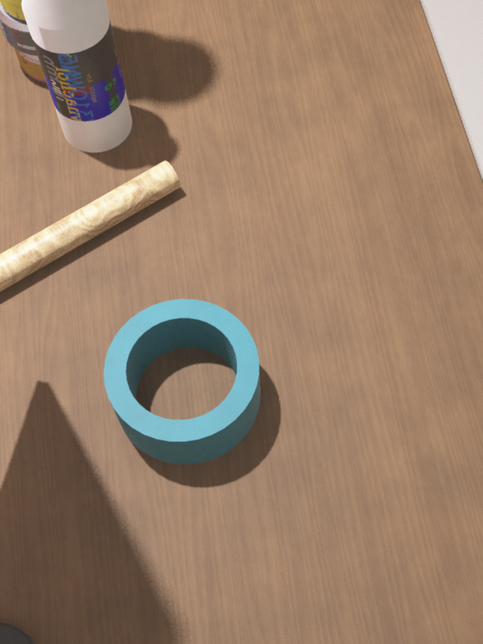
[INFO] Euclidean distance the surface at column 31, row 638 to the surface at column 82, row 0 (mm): 430
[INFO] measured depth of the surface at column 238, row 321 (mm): 605
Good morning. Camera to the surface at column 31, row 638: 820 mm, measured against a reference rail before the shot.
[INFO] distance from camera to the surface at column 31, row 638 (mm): 820
